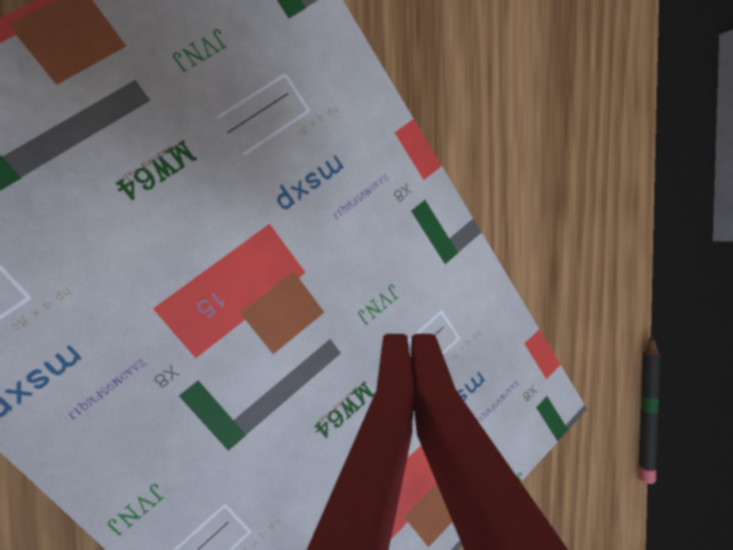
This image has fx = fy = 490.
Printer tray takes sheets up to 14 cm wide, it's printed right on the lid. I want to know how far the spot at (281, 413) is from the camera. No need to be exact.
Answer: 21 cm.
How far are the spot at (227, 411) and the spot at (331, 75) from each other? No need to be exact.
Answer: 15 cm.
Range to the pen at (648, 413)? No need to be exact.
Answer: 29 cm.
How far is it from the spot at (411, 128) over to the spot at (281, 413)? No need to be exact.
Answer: 14 cm.
